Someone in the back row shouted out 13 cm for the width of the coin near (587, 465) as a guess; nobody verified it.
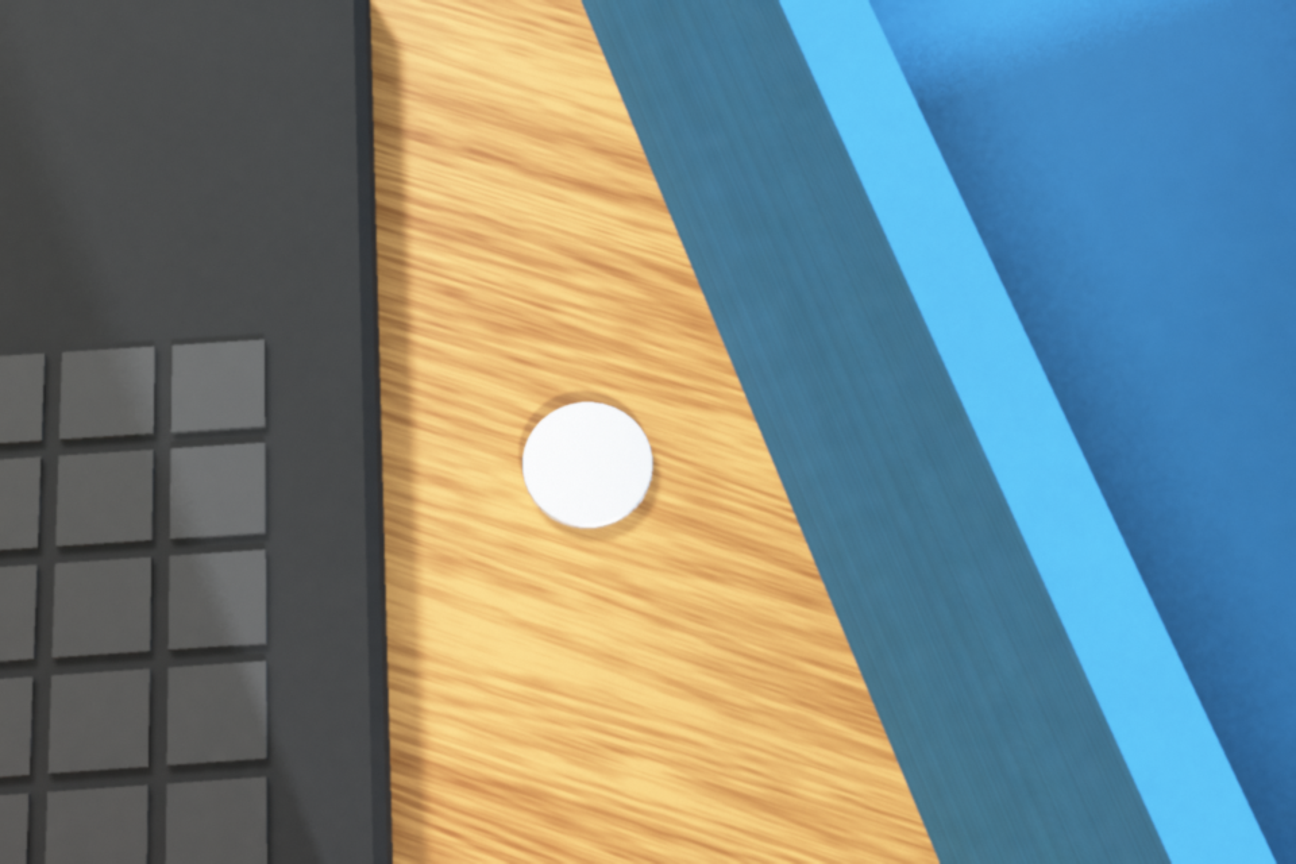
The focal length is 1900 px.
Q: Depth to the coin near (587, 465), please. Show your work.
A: True size ~ 2.3 cm
Edge pixels: (523, 465), (651, 465)
Size in pixels = 651 - 523 = 128 px
Depth = focal length * true size / size in pixels = 1900 * 2.3 / 128 = 34.1 cm
